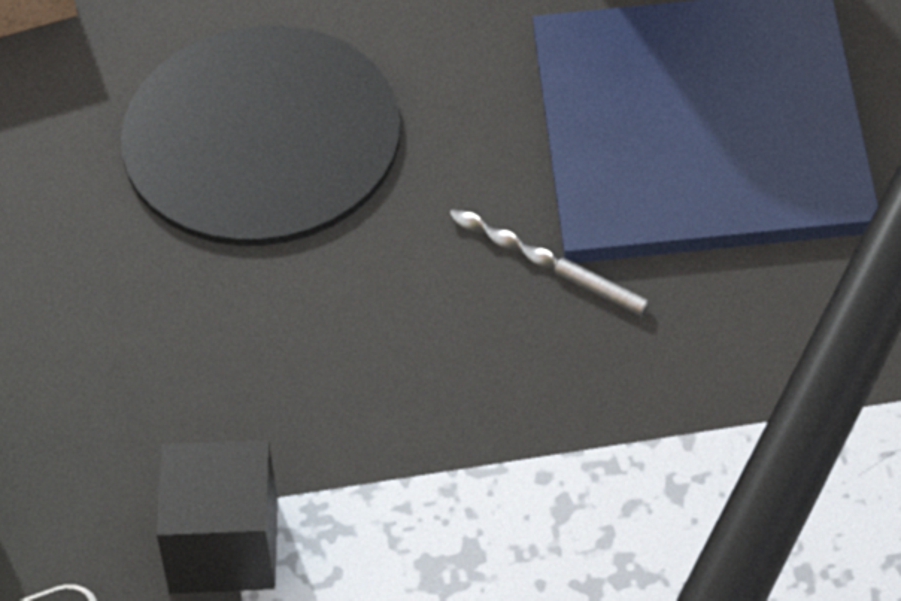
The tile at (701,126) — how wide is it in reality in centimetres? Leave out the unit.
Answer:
10.2
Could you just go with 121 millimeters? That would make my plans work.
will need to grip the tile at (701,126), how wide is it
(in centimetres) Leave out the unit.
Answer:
10.2
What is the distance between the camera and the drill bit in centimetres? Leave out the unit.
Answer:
106.5
